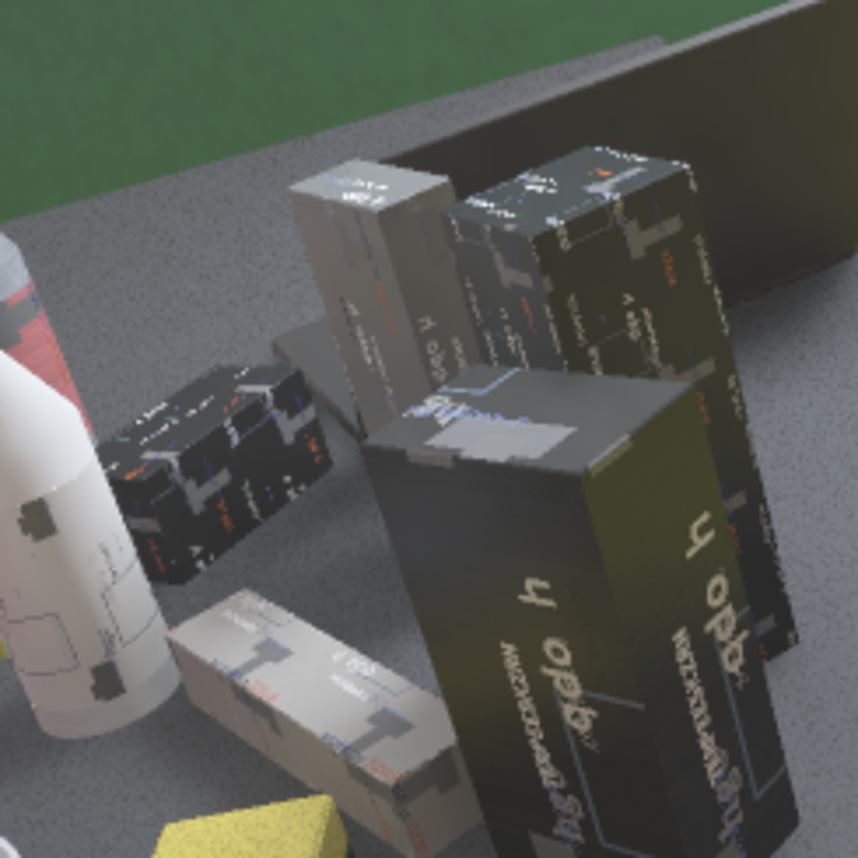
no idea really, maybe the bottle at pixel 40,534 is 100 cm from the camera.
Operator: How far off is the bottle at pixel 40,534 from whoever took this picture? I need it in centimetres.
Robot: approximately 77.6 cm
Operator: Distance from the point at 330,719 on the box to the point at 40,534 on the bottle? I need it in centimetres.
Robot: approximately 16.8 cm
